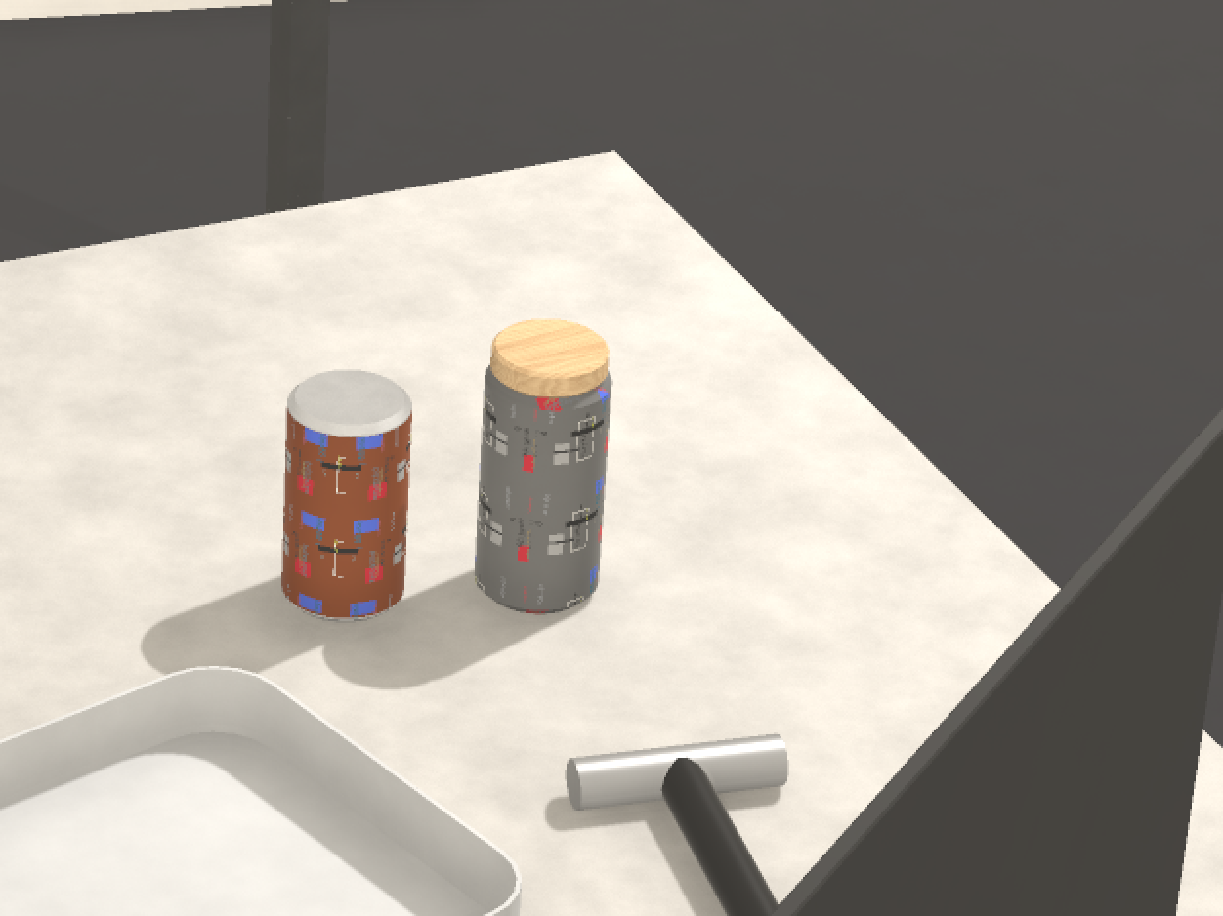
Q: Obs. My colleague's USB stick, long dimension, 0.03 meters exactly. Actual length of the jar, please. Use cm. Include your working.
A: Distance ~ 283.0 cm
Endpoints: (535, 612), (551, 318)
Apparent size = sqrt((551 - 535)**2 + (612 - 318)**2) = 294 px
Focal length ~ 5330 px
Actual size = distance * apparent size / focal length = 283.0 * 294 / 5330 = 15.6 cm
